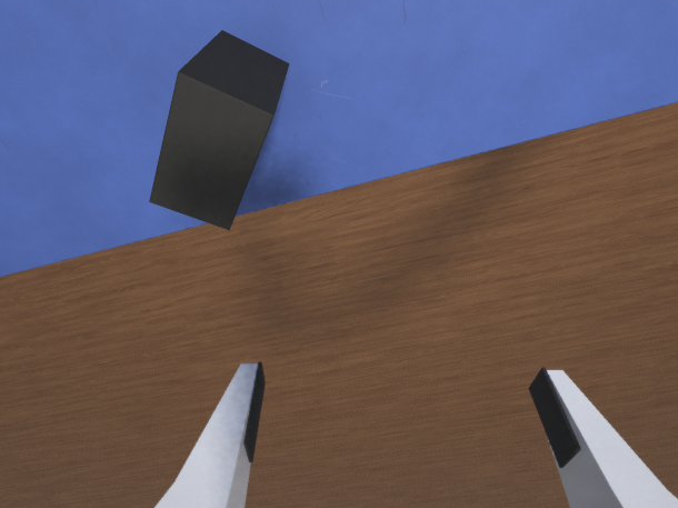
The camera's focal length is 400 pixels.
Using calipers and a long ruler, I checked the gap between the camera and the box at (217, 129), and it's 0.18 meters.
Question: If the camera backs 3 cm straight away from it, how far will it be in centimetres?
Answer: 21 cm.

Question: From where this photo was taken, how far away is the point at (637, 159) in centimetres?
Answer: 113.4 cm.

